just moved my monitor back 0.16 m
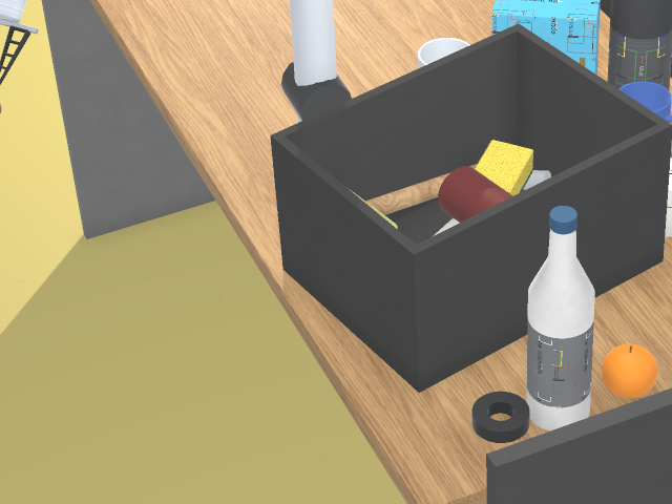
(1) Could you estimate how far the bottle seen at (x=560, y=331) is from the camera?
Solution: 2.15 m
